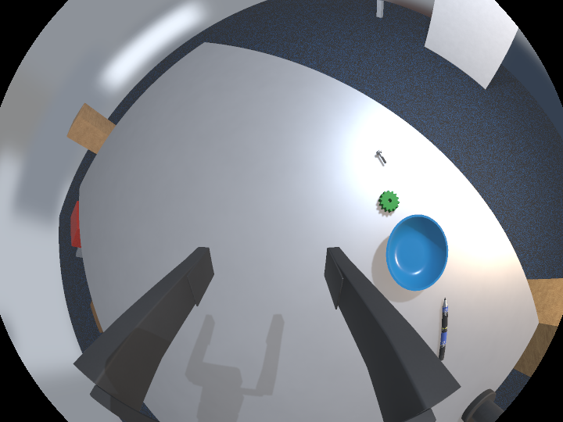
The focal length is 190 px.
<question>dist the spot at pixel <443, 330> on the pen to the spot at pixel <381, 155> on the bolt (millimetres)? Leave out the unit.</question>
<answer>278</answer>
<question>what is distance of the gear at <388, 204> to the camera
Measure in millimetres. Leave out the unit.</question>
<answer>220</answer>
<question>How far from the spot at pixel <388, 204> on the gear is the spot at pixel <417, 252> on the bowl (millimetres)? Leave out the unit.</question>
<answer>79</answer>
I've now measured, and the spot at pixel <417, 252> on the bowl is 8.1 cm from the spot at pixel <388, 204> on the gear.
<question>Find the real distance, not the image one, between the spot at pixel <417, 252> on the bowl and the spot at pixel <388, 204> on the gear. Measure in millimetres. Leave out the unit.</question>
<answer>81</answer>
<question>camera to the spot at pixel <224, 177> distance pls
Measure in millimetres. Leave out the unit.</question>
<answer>308</answer>
